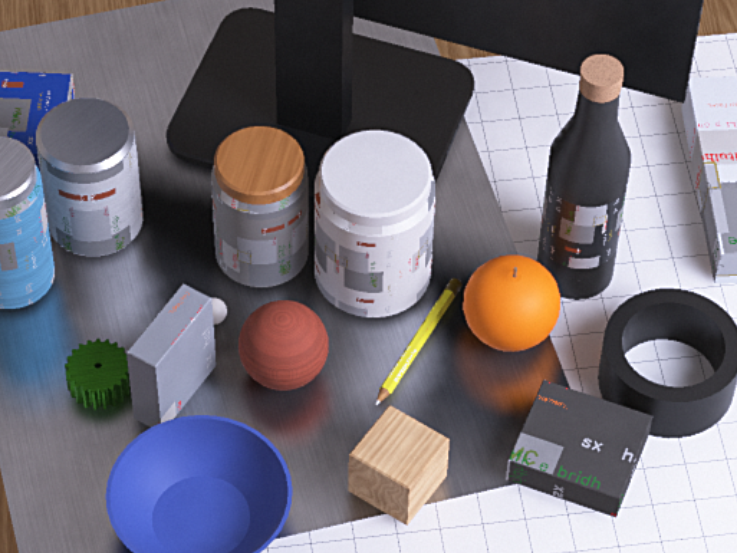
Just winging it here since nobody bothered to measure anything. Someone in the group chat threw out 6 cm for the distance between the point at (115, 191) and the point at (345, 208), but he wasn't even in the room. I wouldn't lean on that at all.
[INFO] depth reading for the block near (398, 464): 172 cm
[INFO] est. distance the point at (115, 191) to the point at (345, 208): 19 cm
